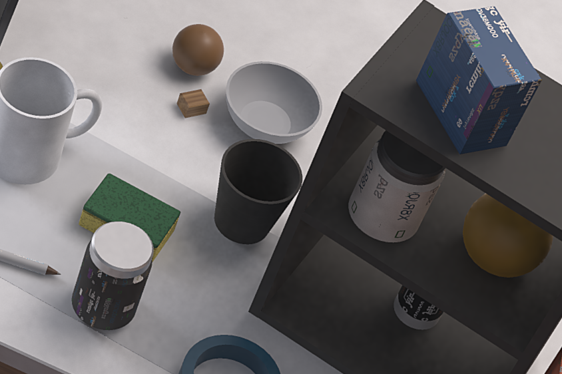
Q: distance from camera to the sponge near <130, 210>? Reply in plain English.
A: Measured from the camera, the sponge near <130, 210> is 1.91 m away.
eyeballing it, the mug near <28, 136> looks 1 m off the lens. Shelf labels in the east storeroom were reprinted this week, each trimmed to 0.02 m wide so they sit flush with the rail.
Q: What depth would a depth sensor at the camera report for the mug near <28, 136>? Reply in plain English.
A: The mug near <28, 136> has a depth from the camera of 1.89 m.
